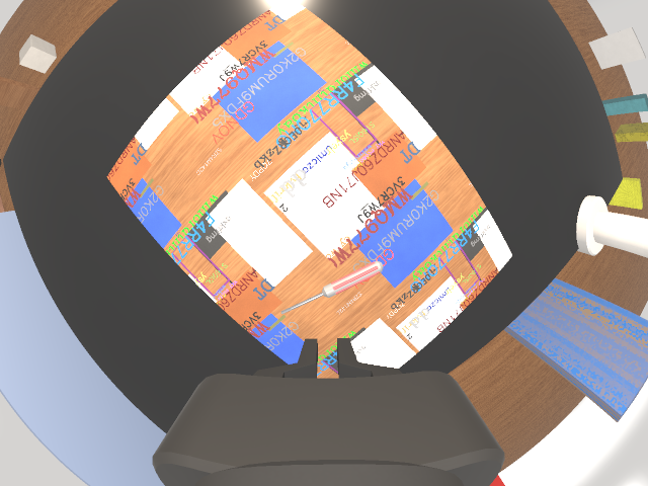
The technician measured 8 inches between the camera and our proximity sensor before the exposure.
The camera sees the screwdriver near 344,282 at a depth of 8 inches.
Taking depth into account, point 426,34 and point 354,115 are 5 inches apart.
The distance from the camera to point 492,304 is 10 inches.
